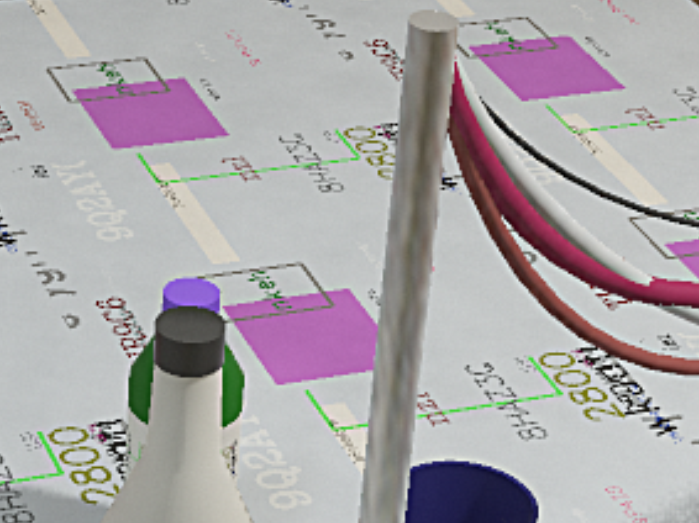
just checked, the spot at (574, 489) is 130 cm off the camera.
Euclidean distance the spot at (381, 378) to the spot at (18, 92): 73.3 cm
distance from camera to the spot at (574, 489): 130 cm
